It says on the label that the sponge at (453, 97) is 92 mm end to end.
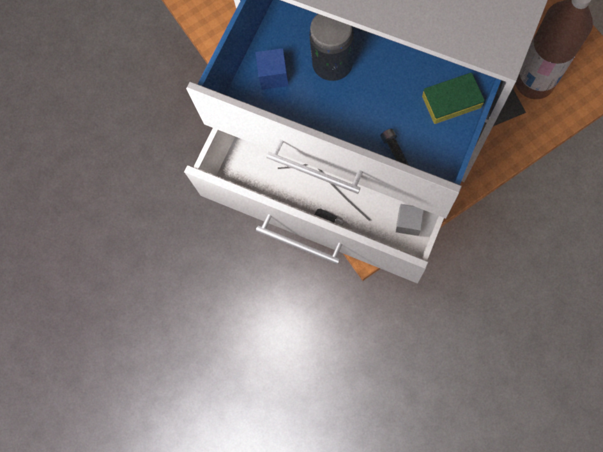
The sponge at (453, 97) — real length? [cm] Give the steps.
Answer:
Actual size ≈ 9.2 cm (from the question)
There's nothing to calculate: the length is 9.2 cm.
